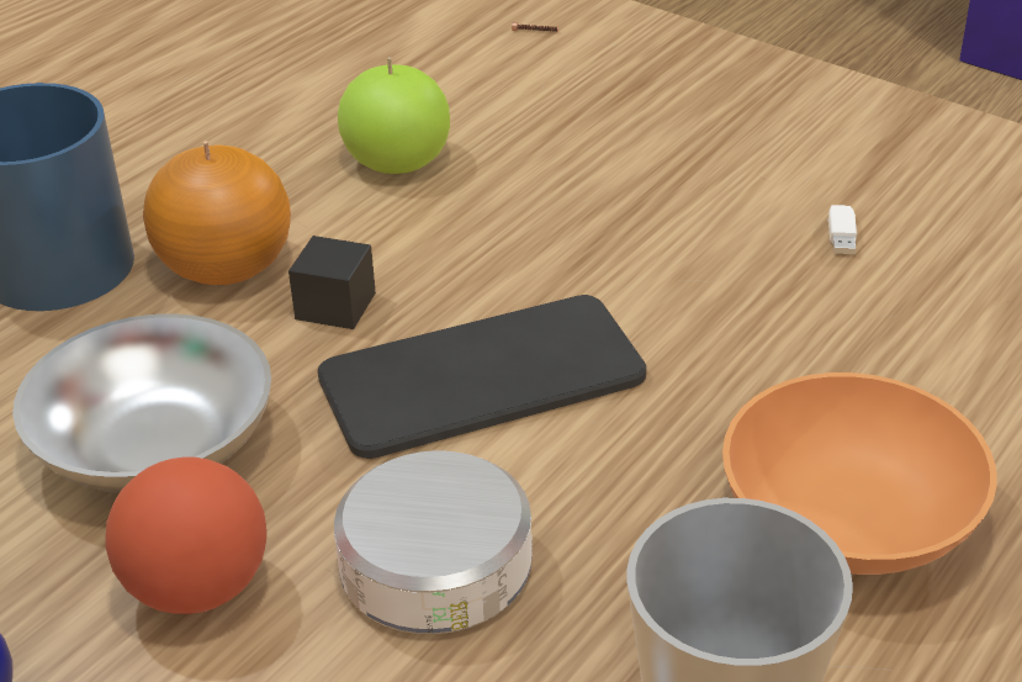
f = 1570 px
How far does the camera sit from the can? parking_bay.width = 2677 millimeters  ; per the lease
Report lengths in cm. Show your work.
Physical size ≈ 8.2 cm
Opposite edges: (336, 545), (530, 538)
Apparent size = √((530 - 336)² + (545 - 538)²) = 194 px
Distance = focal length · physical size / apparent size = 1570 · 8.2 / 194 = 66.4 cm
